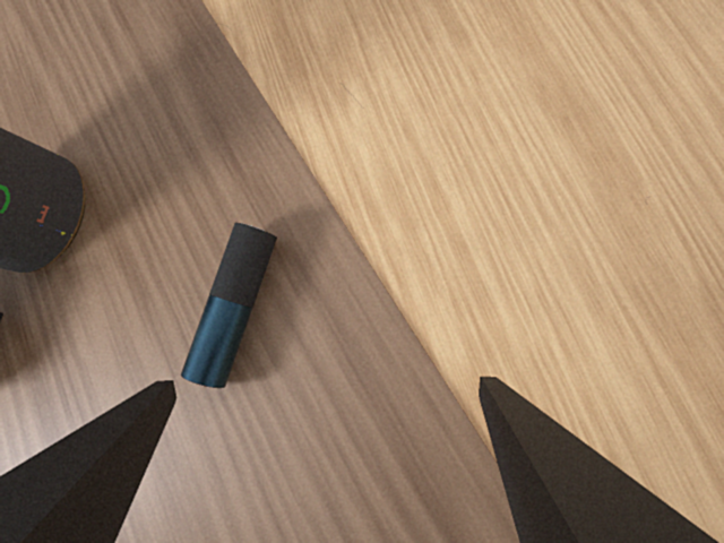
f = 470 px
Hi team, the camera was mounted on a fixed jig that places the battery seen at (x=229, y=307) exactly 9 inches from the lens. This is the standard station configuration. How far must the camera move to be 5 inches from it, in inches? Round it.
4 inches.

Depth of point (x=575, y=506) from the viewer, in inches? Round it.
4 inches.

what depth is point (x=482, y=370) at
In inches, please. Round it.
8 inches.

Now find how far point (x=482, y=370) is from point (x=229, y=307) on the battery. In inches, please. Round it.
5 inches.

